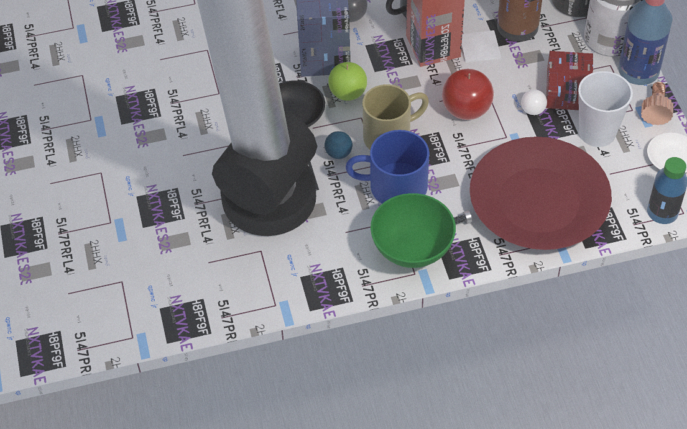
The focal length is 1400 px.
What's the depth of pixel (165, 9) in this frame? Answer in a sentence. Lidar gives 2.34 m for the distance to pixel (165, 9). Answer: That's 2.34 m.
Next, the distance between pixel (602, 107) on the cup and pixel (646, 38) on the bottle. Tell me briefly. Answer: 0.12 m
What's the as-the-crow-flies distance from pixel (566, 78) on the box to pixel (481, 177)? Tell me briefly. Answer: 0.23 m
